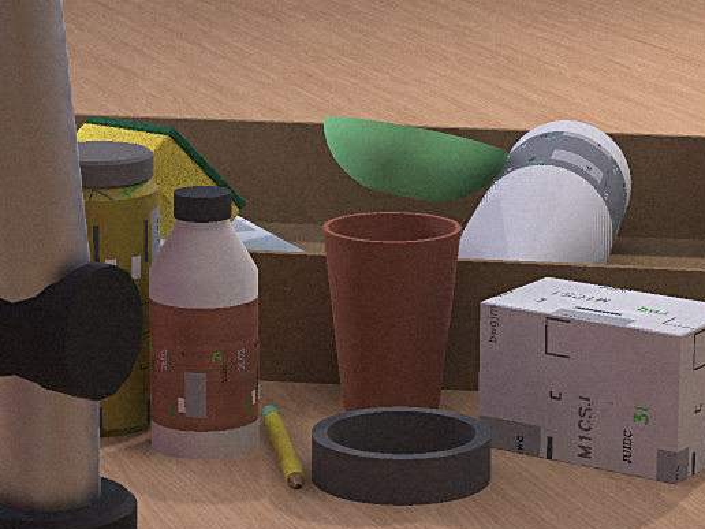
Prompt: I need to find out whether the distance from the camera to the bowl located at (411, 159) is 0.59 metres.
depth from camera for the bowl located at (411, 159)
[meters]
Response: 1.78 metres

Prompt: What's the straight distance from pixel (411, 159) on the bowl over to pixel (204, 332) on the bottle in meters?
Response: 0.36 metres

